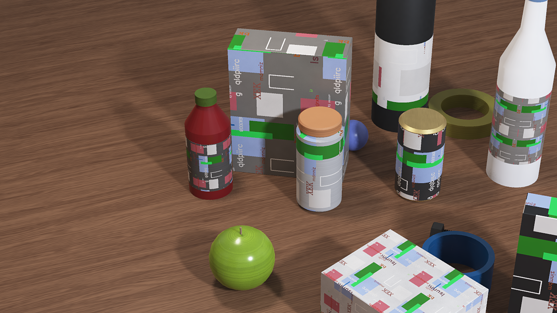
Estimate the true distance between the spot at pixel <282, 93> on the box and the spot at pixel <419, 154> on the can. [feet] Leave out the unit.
0.7
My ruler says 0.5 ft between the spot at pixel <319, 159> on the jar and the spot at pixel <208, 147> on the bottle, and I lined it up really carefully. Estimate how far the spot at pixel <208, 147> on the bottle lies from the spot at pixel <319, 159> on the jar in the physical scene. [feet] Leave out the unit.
0.5
